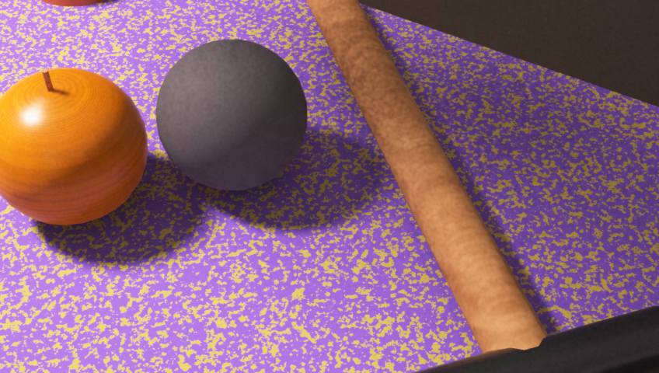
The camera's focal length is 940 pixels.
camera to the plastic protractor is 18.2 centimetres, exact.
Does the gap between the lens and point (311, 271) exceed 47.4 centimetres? Nope.
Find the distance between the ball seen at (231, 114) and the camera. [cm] 38.3
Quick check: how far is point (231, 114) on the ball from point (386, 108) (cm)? 8.2
